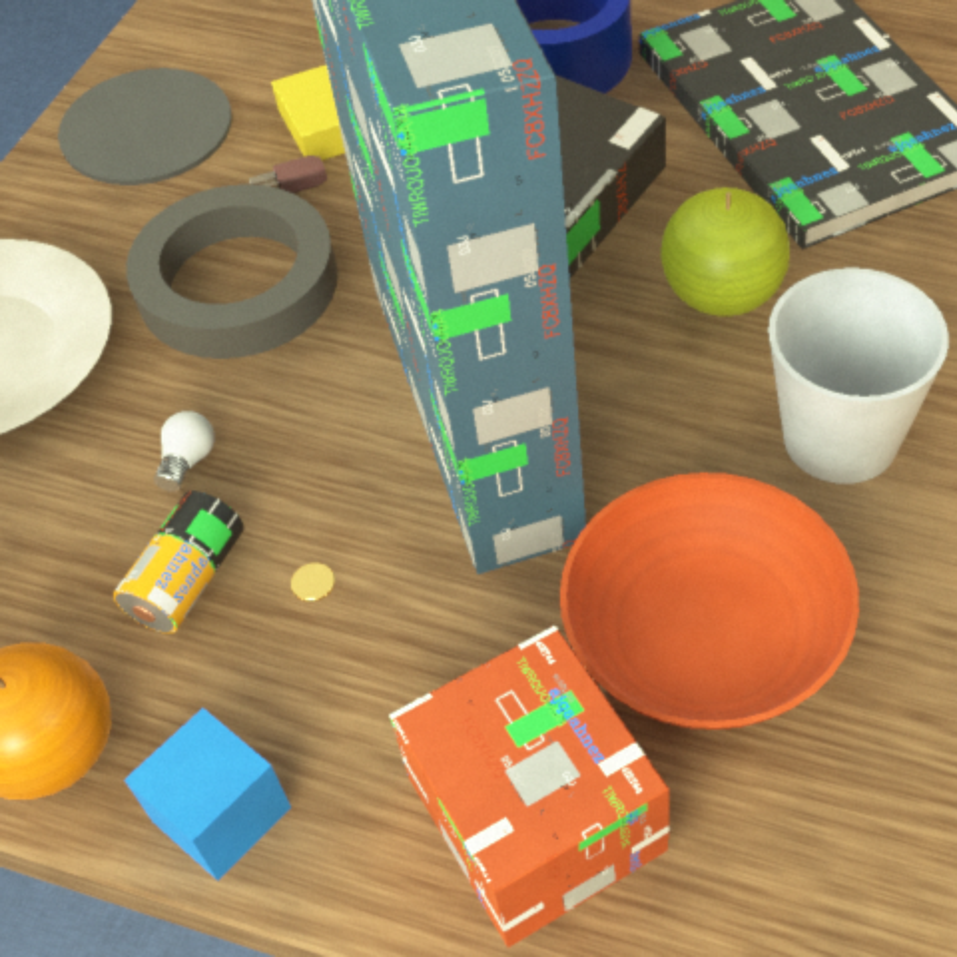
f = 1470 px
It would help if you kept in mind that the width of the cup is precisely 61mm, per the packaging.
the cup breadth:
61mm.
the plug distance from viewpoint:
659mm.
